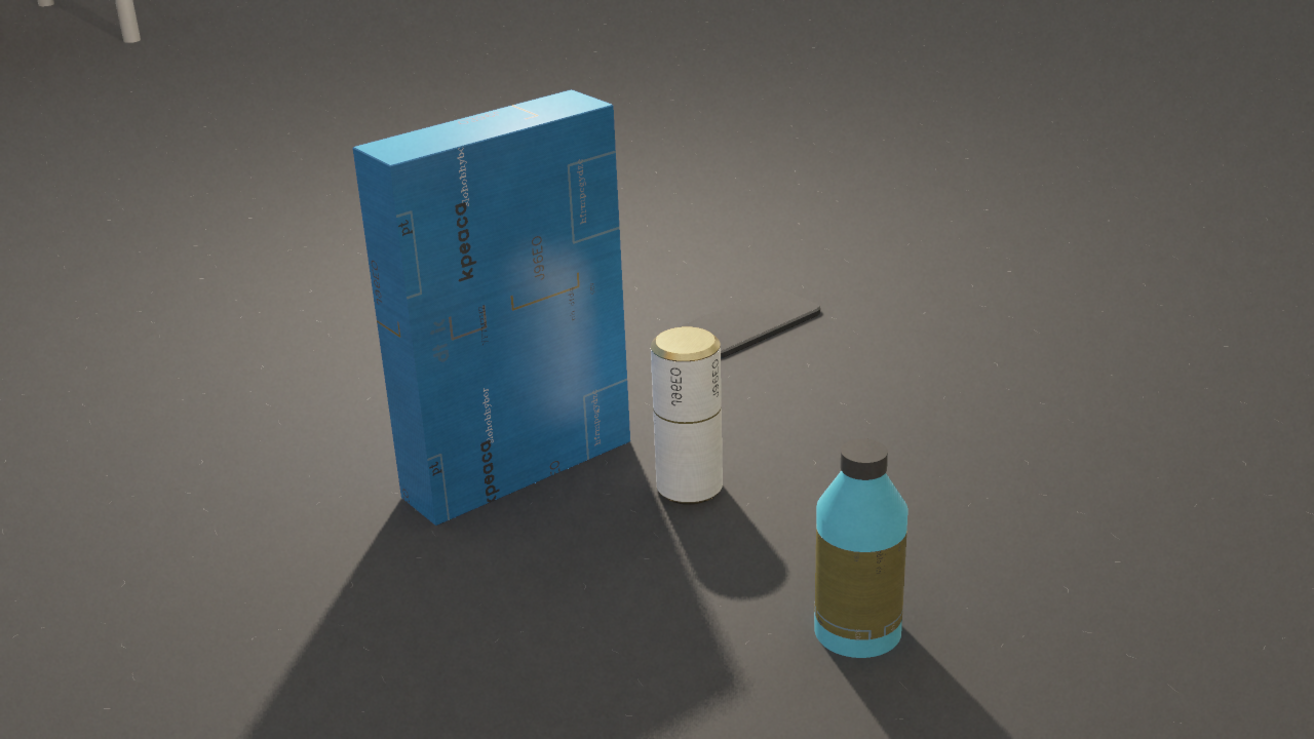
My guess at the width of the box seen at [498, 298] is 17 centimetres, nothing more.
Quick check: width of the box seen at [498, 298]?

My estimate is 19.9 centimetres.

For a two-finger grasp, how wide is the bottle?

Just about 5.8 centimetres.

